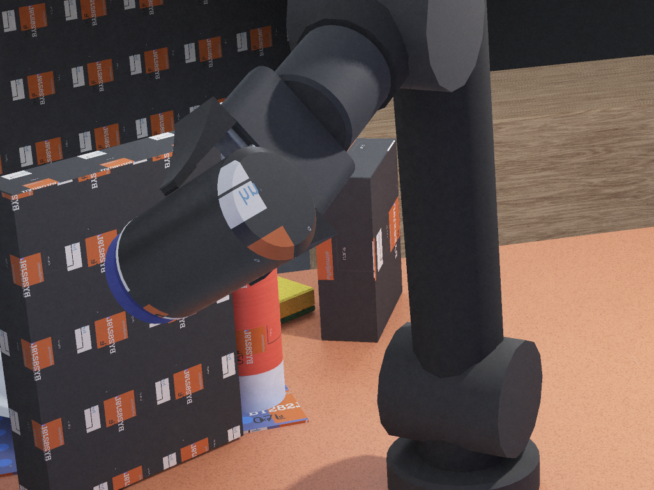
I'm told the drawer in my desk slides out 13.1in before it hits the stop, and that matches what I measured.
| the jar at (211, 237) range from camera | 33.8in |
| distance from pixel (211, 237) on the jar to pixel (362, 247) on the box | 29.8in |
